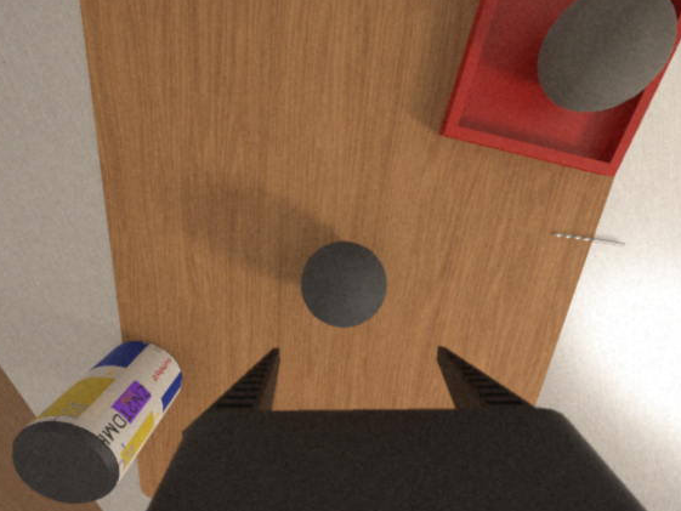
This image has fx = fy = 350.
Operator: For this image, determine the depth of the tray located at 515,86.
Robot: 25.8 centimeters.
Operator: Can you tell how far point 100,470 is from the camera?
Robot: 23.3 centimeters.
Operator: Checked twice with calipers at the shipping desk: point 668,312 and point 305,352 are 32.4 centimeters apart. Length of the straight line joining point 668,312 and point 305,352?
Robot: 32.4 centimeters.
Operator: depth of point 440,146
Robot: 27.3 centimeters.
